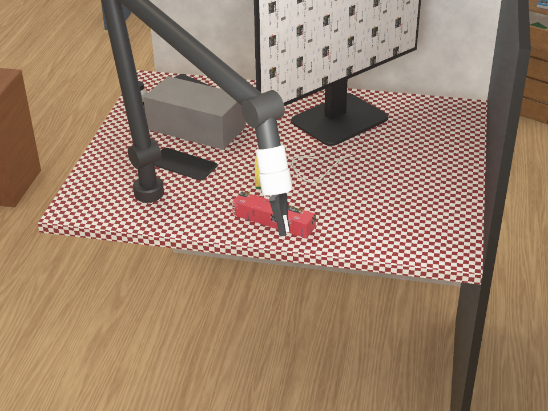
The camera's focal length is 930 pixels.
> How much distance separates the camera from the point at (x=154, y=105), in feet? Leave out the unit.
7.8
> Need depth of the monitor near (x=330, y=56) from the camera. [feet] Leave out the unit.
7.6
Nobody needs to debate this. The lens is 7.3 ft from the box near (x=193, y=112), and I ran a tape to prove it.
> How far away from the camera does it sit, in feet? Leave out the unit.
7.3
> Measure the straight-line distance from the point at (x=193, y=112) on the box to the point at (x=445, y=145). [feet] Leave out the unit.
2
